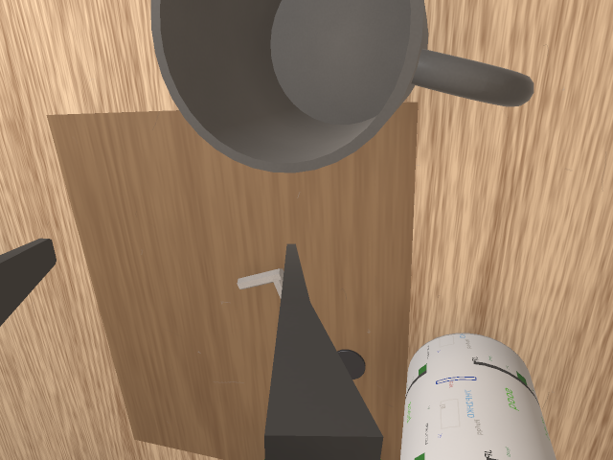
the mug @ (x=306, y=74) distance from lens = 19.8cm
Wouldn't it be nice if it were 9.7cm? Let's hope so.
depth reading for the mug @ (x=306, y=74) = 19.8cm
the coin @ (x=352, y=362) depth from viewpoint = 25.5cm
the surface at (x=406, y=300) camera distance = 23.1cm
